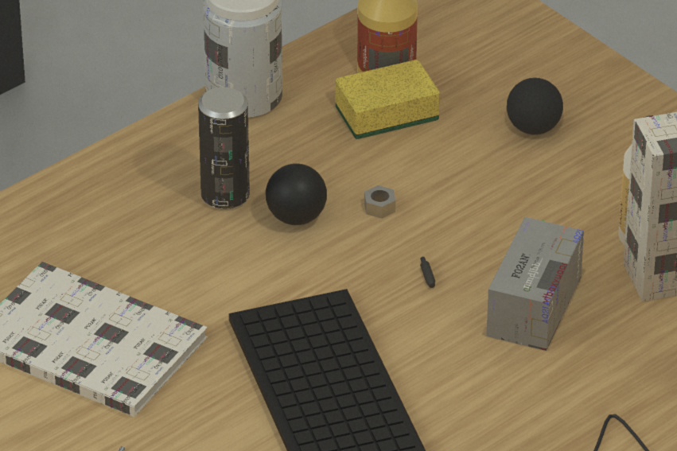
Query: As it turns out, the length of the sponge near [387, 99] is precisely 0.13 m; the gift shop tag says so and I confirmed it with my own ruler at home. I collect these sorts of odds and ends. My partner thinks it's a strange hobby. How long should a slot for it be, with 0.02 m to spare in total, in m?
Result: 0.15 m
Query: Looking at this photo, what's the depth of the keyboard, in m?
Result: ~4.18 m
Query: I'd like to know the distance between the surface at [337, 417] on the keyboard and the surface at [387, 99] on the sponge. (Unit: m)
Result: ~0.57 m
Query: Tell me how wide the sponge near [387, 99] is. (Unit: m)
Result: ~0.09 m
